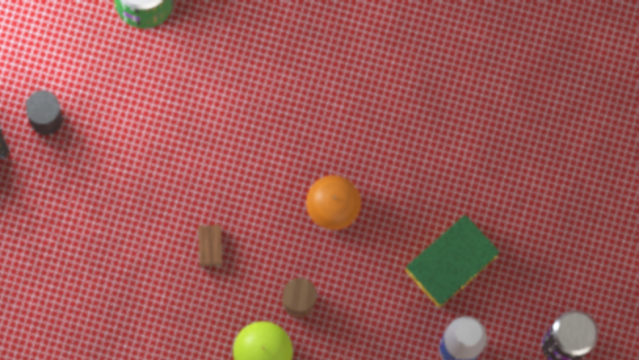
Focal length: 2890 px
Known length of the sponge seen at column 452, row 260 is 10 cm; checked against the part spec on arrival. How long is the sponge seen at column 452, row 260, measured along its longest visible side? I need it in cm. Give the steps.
Physical size ≈ 10.0 cm (given)
There's nothing to calculate: the length is 10.0 cm.
